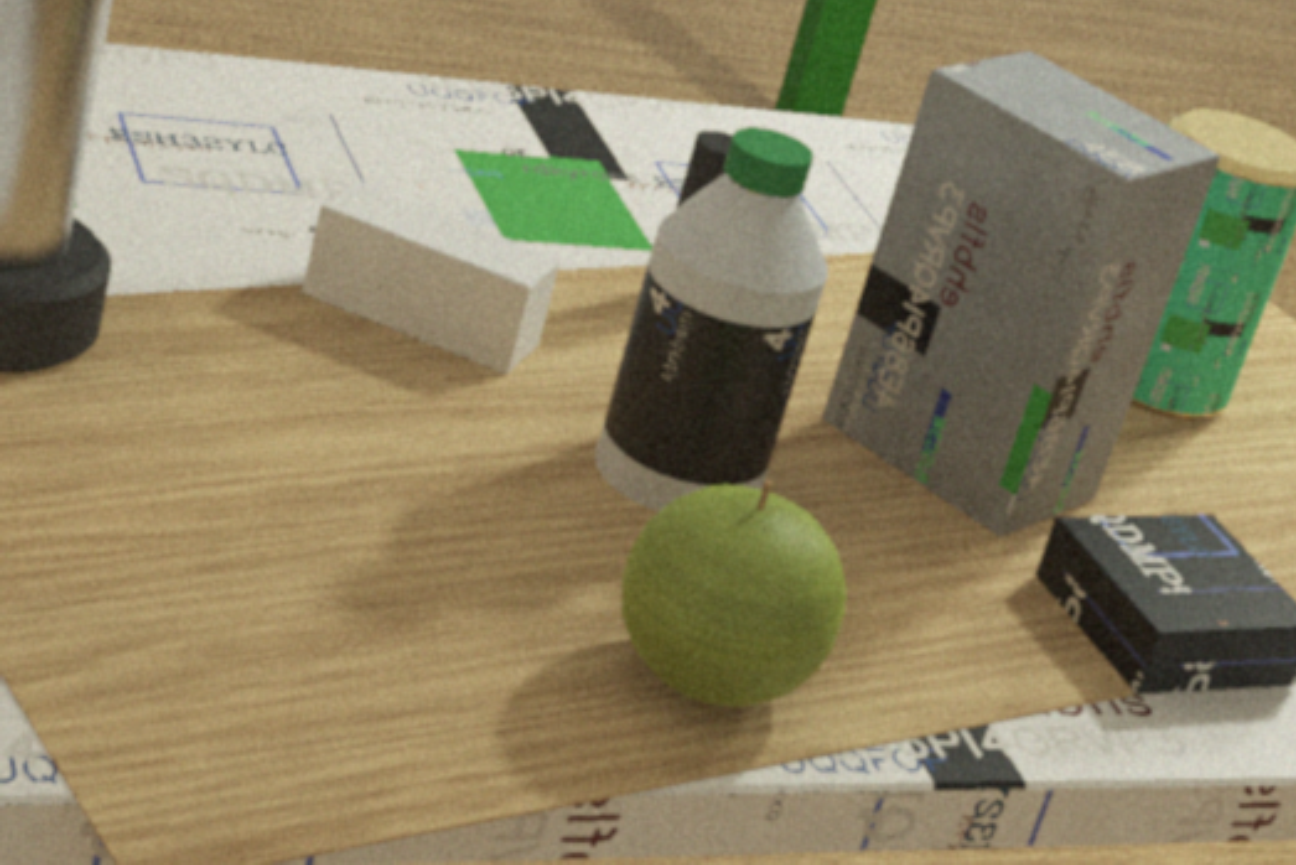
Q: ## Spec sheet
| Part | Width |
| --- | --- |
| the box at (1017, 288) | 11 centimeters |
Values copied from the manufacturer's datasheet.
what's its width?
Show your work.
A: Real size ≈ 11.0 cm, as given
So the width is 11.0 cm.
